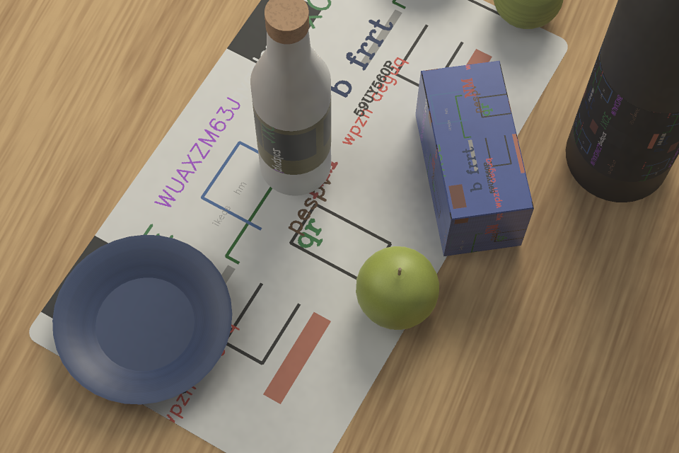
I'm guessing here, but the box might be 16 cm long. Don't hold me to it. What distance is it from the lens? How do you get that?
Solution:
True span ≈ 15.0 cm
Edge pixels: (455, 67), (492, 249)
Span in pixels = √((492 − 455)² + (249 − 67)²) = 186 px
Focal length ≈ 1290 px
Depth = focal length × true span / span in pixels = 1290 × 15.0 / 186 = 104.0 cm
